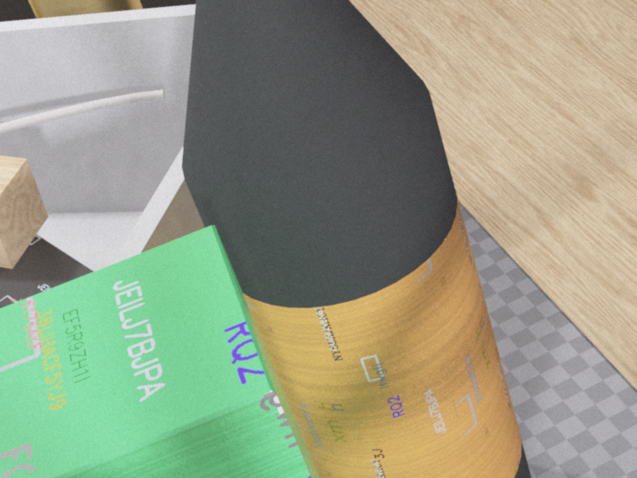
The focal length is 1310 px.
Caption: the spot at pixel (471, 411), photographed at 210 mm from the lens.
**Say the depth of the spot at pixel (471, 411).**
210 mm

